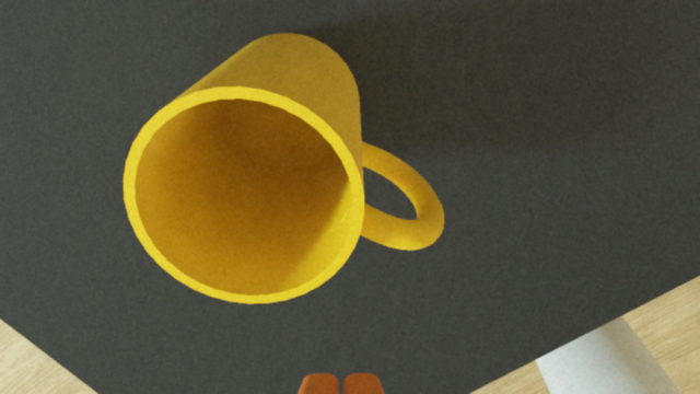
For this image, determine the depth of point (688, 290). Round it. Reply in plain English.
Close to 102 centimetres.

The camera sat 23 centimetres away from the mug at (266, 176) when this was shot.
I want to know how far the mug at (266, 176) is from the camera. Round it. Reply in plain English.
I'll go with the given 23 centimetres.

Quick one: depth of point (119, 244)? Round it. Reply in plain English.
The camera is 27 centimetres from point (119, 244).

